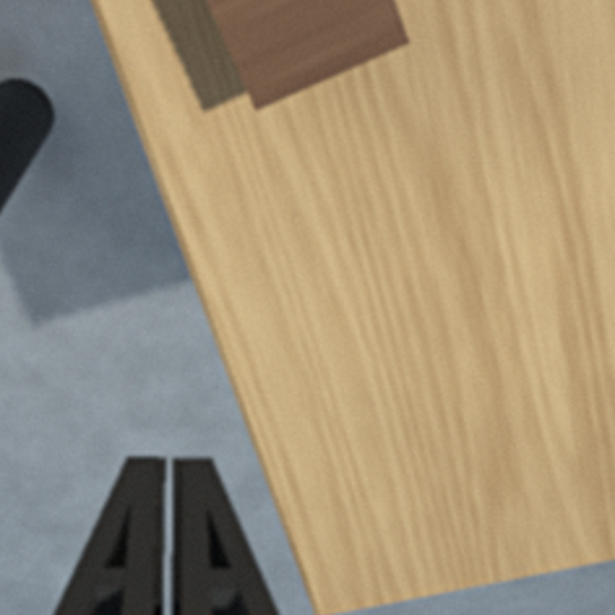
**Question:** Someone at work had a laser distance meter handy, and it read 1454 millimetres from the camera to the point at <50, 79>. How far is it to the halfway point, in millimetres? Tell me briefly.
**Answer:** Going by the figure you gave, it's 727 millimetres.

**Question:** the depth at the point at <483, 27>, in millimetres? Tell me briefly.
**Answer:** The point at <483, 27> is at a depth of 267 millimetres.

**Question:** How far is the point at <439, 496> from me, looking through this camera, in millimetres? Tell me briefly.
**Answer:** The z-distance from the camera to the point at <439, 496> is 339 millimetres.

